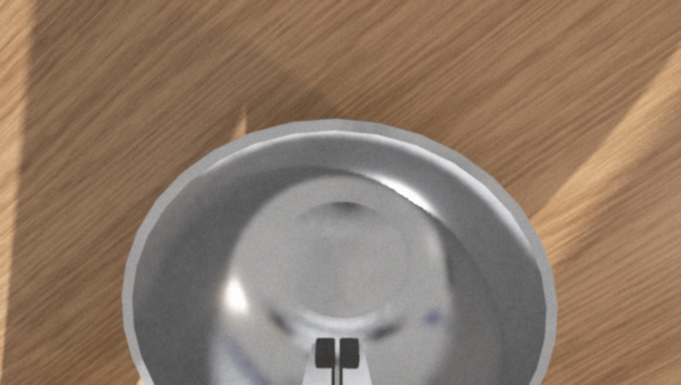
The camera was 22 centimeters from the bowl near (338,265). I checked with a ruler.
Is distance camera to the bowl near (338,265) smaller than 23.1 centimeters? yes
